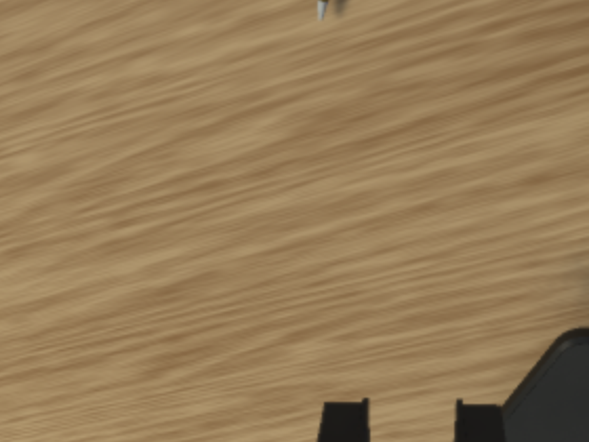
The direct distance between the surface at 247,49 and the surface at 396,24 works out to 4.4 cm.
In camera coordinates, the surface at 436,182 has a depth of 20.6 cm.
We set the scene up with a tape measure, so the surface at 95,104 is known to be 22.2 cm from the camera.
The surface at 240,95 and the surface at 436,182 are 6.4 cm apart.
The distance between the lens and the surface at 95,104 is 22.2 cm.
